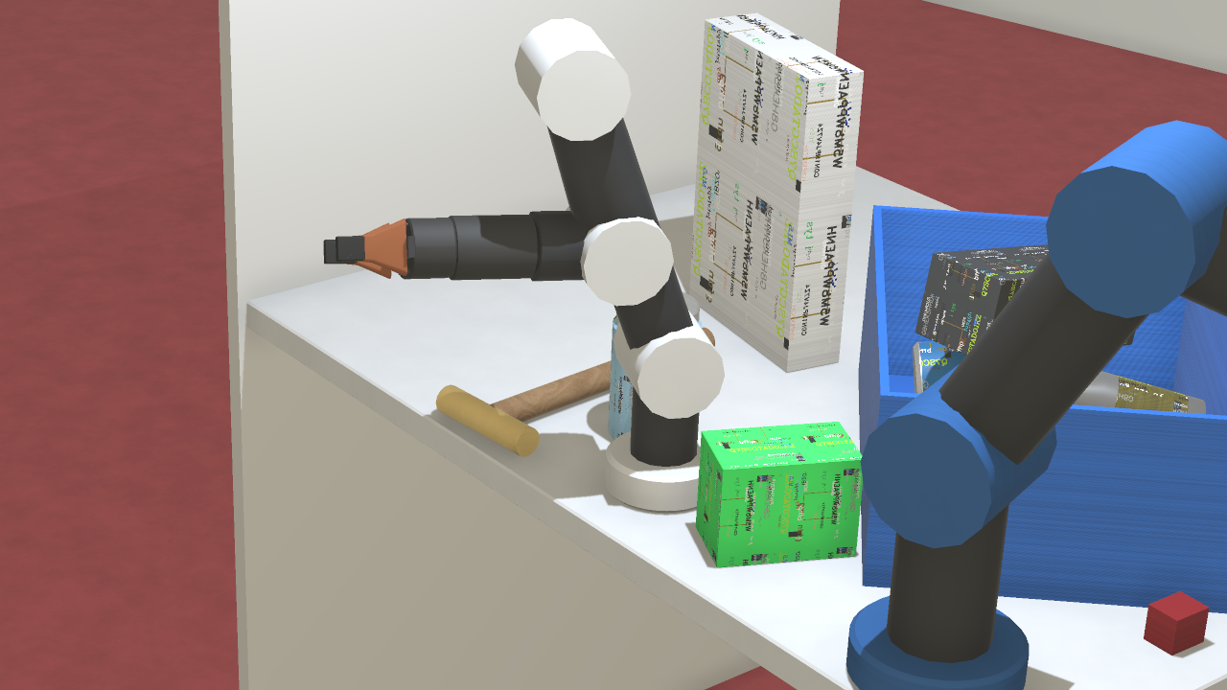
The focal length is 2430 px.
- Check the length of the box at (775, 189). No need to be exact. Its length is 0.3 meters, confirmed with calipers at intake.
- 0.3 meters
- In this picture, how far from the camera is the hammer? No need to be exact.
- Roughly 2.1 meters
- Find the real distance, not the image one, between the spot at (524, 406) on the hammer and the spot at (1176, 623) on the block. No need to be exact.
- Roughly 0.6 meters
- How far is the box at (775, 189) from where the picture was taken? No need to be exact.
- Roughly 2.2 meters
